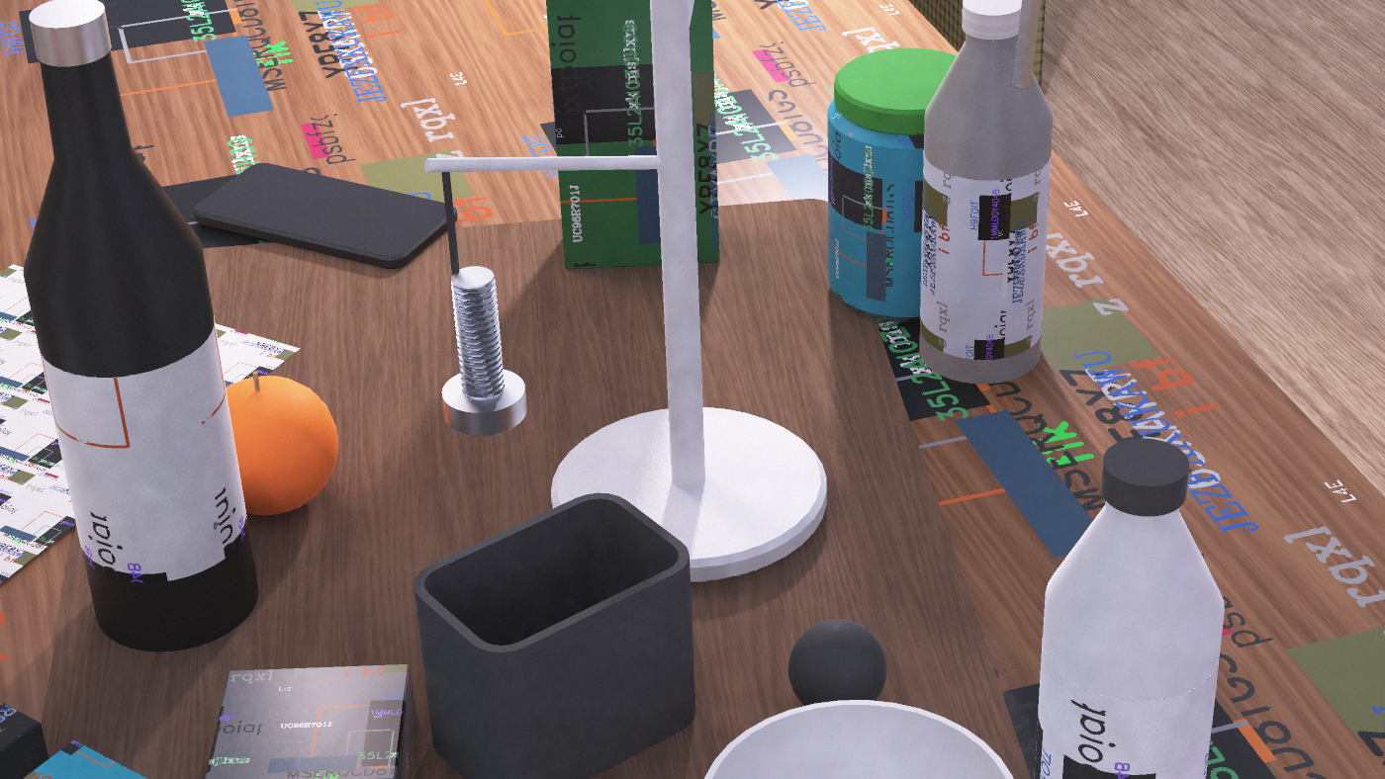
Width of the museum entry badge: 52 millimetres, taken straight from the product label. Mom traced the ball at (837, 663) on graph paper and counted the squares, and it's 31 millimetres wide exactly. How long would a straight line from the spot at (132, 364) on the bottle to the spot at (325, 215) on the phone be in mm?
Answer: 319
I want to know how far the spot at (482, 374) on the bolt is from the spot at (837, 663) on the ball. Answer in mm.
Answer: 157
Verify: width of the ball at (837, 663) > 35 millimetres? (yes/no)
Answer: No.
